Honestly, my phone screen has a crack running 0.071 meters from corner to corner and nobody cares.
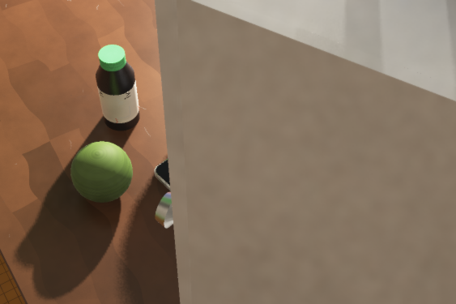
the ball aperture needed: 0.07 meters
